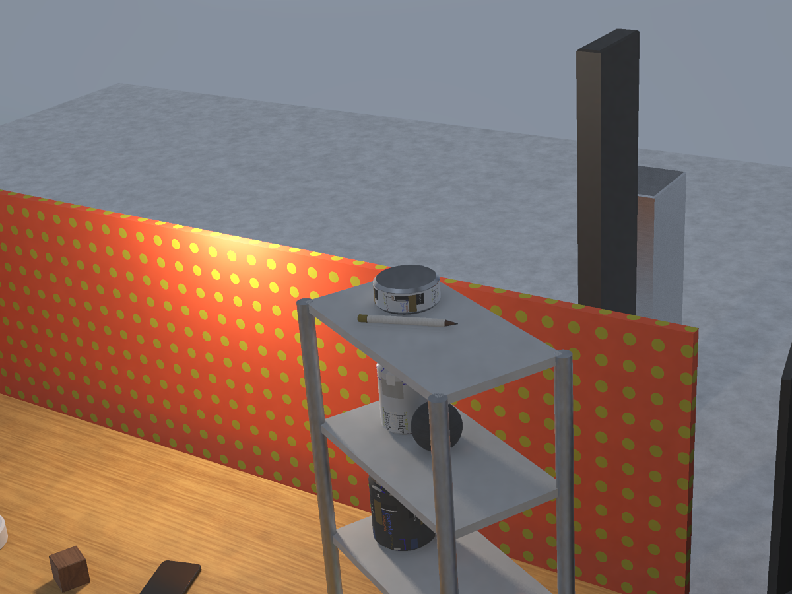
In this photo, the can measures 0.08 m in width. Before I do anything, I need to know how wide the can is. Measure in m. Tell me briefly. It's 0.08 m, as stated.
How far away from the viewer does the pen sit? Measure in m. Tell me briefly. That's 1.51 m.
